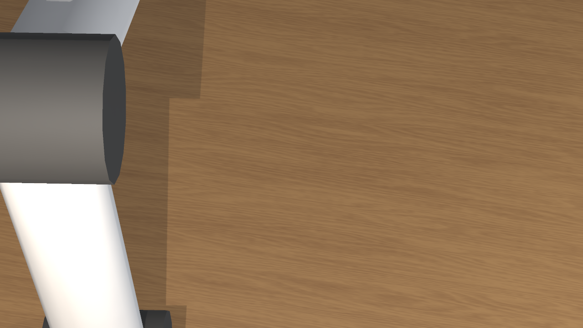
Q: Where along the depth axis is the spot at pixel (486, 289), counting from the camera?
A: 1328 mm.
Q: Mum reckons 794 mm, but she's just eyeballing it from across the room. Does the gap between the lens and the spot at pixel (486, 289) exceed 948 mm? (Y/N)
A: Y.
